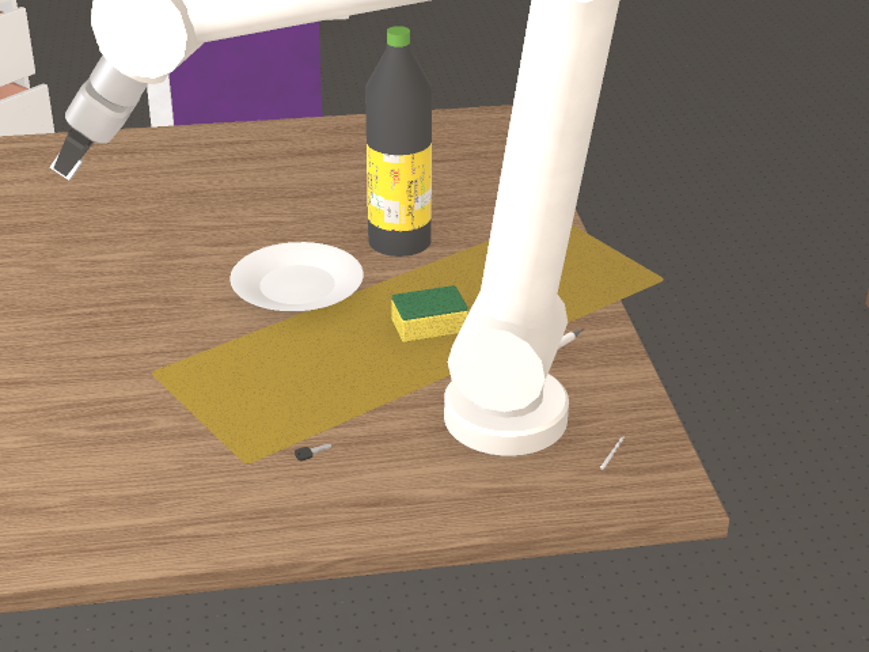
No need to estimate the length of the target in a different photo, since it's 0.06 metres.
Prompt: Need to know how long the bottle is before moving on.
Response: 0.32 metres

